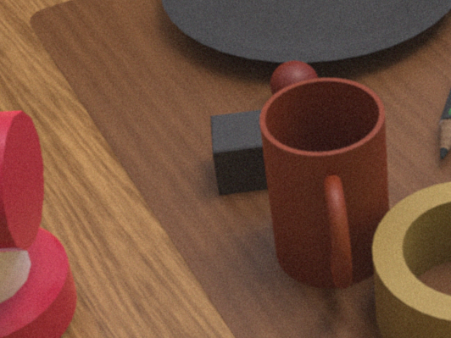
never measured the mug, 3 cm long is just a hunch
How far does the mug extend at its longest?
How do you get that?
Distance ~ 68.3 cm
Endpoints: (320, 78), (330, 288)
Apparent size = sqrt((330 - 320)**2 + (288 - 78)**2) = 210 px
Focal length ~ 1170 px
Physical size = distance * apparent size / focal length = 68.3 * 210 / 1170 = 12.3 cm
